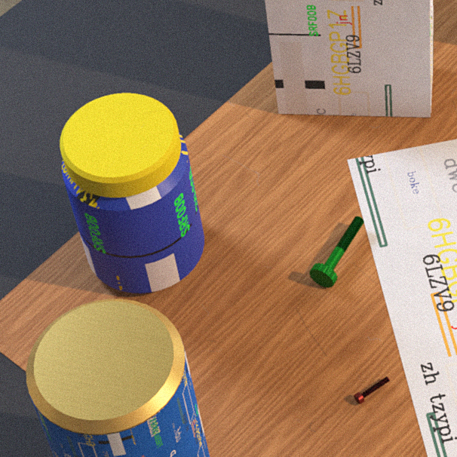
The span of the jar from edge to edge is 60 mm.
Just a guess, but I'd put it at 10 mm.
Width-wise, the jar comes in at 60 mm.
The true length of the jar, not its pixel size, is 106 mm.
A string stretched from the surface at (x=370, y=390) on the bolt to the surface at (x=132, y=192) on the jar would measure 151 mm.
